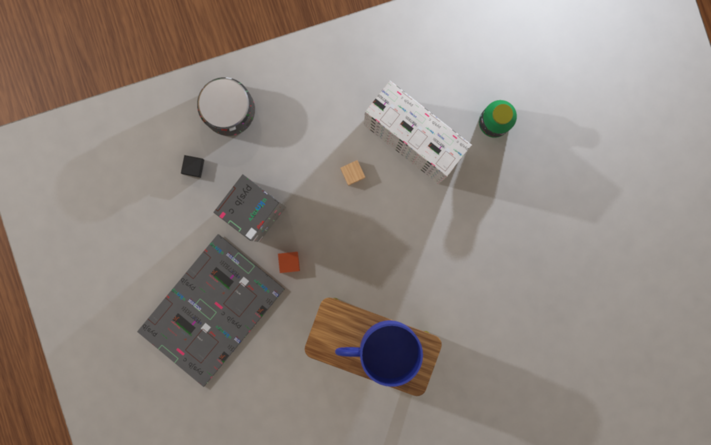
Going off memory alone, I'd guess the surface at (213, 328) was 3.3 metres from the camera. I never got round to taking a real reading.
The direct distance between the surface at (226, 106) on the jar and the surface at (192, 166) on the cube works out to 0.13 metres.
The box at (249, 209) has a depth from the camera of 2.21 metres.
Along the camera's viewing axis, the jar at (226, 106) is 2.33 metres out.
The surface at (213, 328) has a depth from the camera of 2.41 metres.
